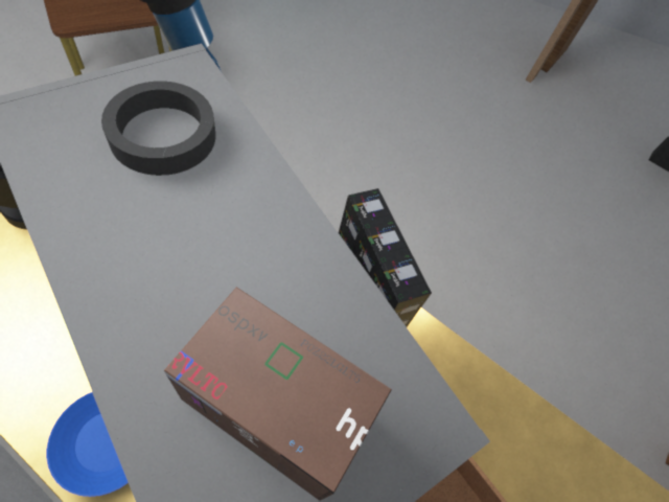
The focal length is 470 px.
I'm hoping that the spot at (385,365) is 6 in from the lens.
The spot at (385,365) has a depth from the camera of 14.7 in.
